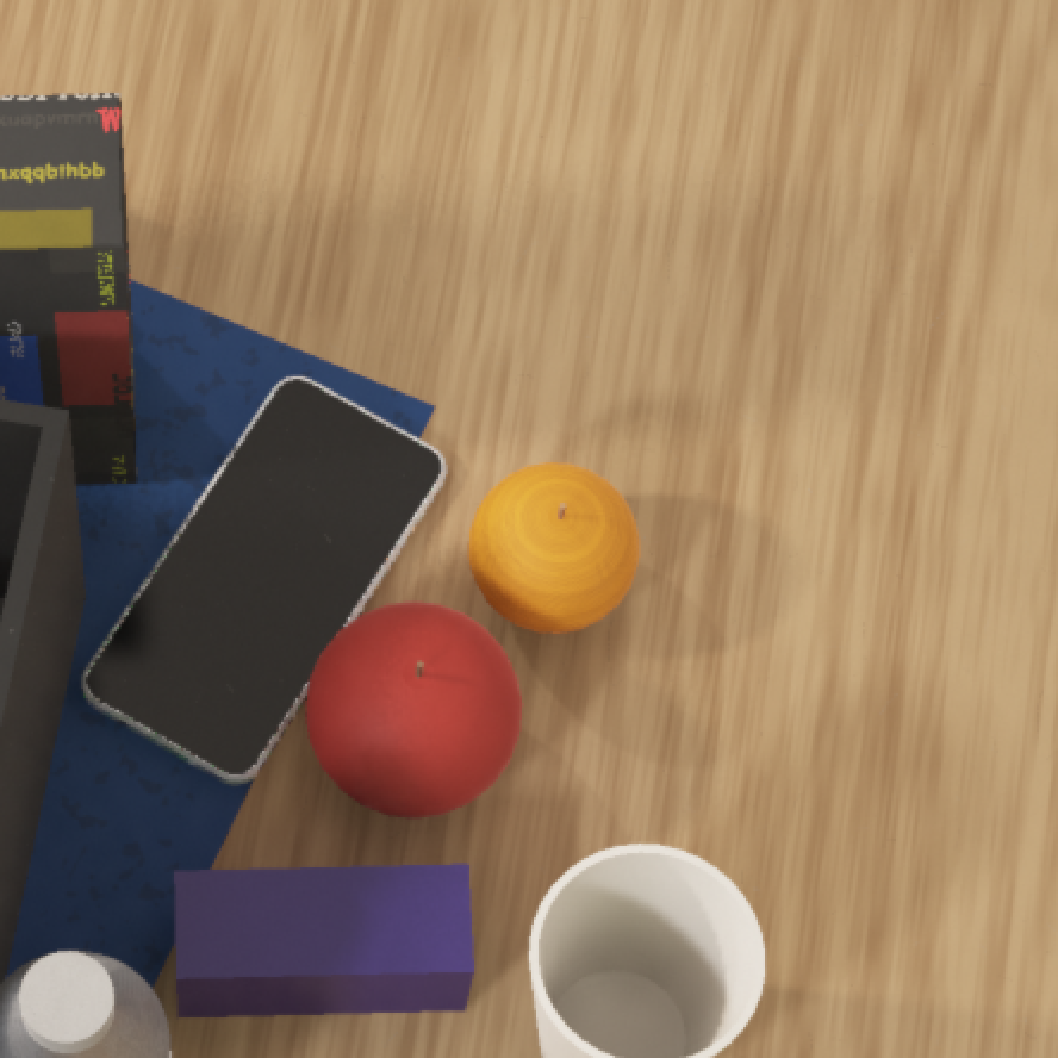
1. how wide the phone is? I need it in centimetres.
7.5 centimetres
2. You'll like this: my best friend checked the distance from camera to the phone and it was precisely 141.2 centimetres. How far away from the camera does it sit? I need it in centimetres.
141.2 centimetres
